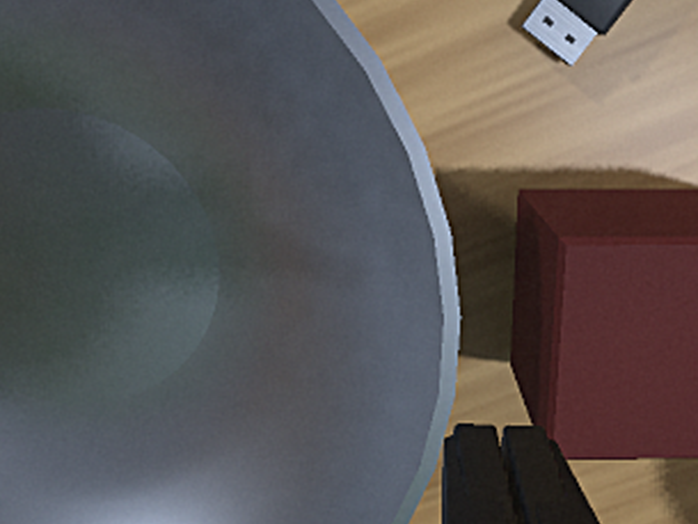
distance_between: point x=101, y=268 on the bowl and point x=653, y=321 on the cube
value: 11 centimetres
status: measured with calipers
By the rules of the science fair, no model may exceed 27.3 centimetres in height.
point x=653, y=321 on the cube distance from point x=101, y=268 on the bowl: 11 centimetres
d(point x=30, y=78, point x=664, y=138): 12.7 centimetres
